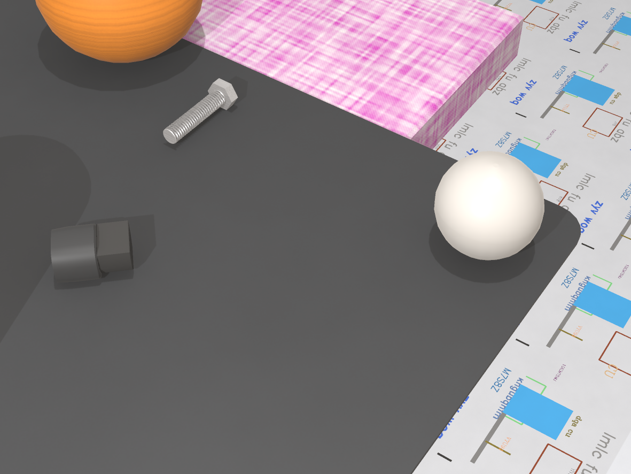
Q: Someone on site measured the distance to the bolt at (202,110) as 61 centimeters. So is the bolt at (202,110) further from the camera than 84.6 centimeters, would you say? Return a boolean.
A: False
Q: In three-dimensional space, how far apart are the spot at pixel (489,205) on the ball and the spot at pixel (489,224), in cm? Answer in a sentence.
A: A straight line from the spot at pixel (489,205) on the ball to the spot at pixel (489,224) would be 1 centimeter long.
